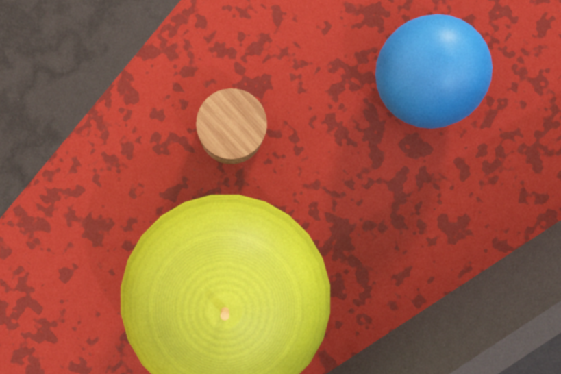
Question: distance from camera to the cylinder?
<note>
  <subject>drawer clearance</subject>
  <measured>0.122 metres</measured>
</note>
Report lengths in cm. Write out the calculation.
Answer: Physical span ≈ 2.6 cm
Opposite edges: (199, 136), (265, 114)
Span in the image = √((265 - 199)² + (136 - 114)²) = 70 px
Focal length ≈ 680 px
Distance from the camera = focal length · physical span / span in the image = 680 · 2.6 / 70 = 25.3 cm
